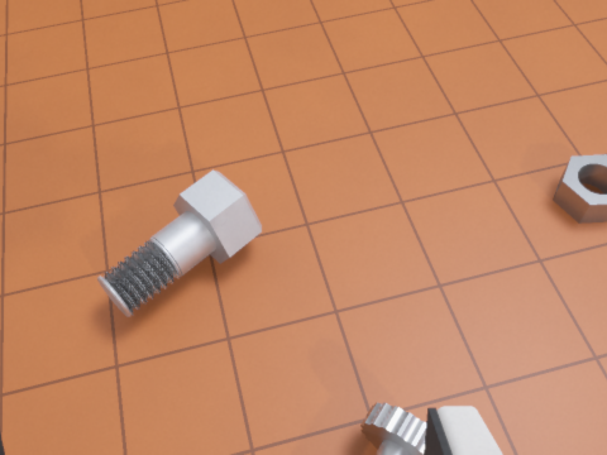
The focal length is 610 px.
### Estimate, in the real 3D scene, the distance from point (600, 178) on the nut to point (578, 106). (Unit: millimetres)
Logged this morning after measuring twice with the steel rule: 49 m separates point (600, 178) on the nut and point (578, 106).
About 49 mm, going by the photo. Is 49 m a typo?

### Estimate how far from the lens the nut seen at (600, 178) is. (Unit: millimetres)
267 mm or so.

